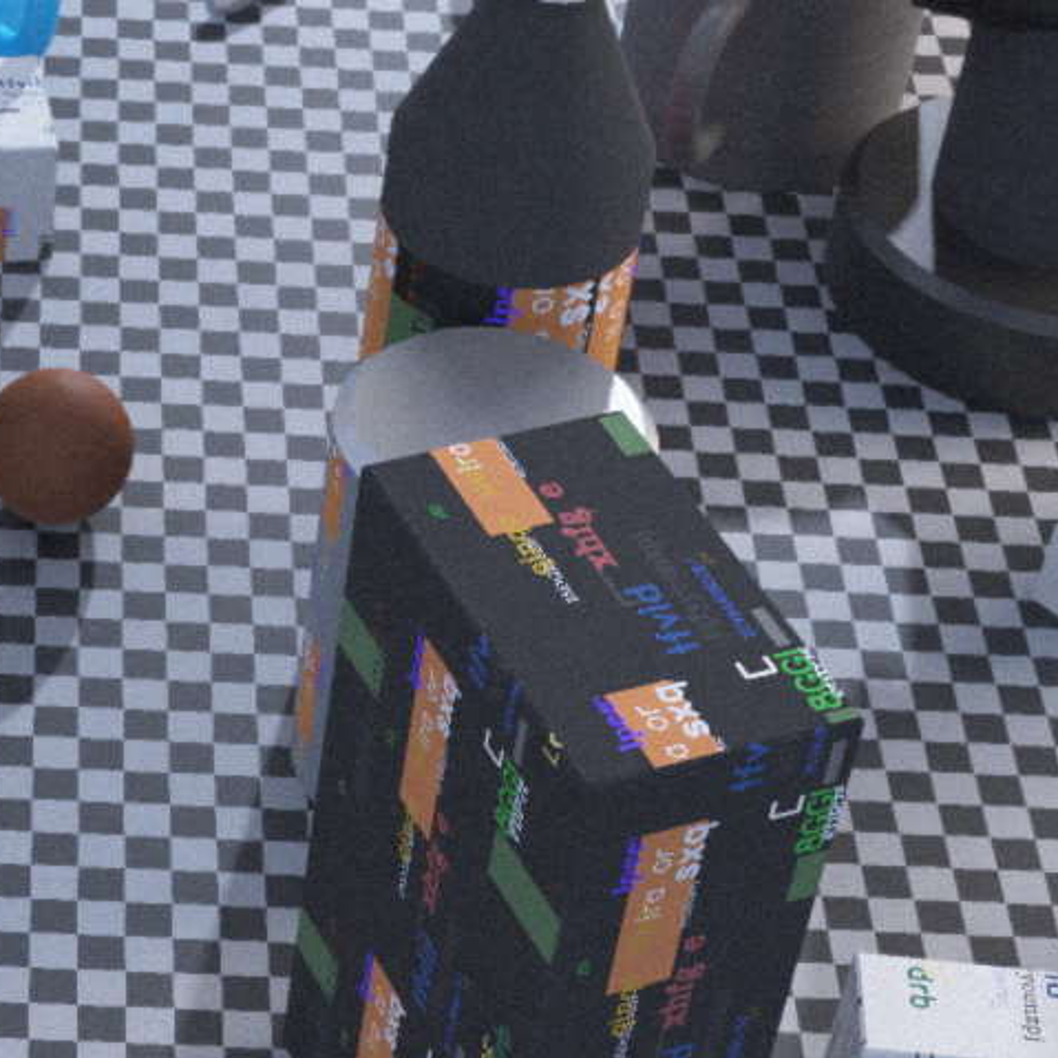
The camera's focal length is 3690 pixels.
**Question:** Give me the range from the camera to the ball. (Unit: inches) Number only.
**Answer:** 36.9

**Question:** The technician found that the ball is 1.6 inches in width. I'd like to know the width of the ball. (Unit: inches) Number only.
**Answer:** 1.6

